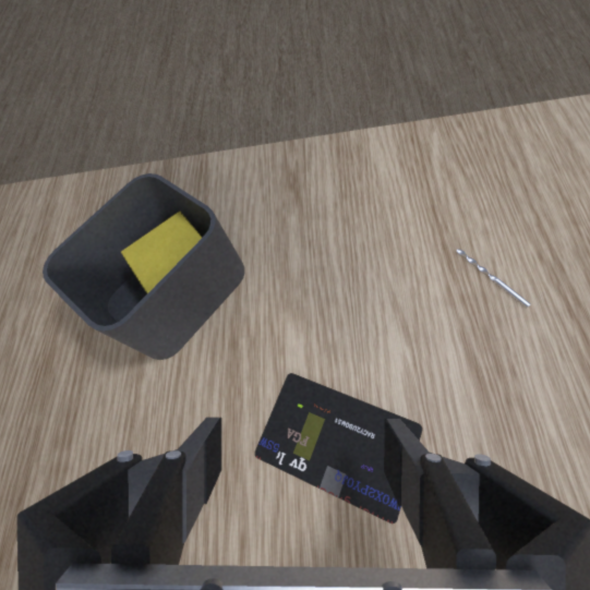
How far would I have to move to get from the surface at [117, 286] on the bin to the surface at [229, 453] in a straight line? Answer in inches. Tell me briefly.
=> Somewhere around 5.9 in.
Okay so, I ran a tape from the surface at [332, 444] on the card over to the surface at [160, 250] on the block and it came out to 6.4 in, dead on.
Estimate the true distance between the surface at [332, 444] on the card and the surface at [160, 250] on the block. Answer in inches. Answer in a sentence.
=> No need to estimate: it's 6.4 in.
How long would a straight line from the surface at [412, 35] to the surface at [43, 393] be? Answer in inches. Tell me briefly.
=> Straight line: 84.7 in.
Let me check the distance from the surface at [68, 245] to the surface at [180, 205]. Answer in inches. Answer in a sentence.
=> I get 2.9 in.
